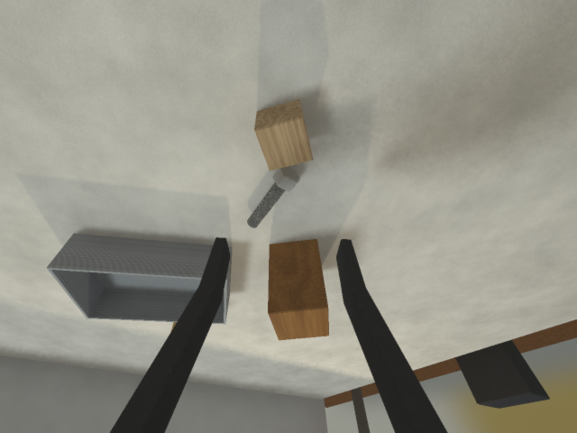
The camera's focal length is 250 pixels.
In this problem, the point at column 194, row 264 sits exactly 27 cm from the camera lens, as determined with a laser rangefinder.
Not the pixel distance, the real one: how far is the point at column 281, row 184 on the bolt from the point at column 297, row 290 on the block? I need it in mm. 106 mm.
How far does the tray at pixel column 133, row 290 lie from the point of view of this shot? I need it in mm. 345 mm.
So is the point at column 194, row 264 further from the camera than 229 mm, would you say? Yes.
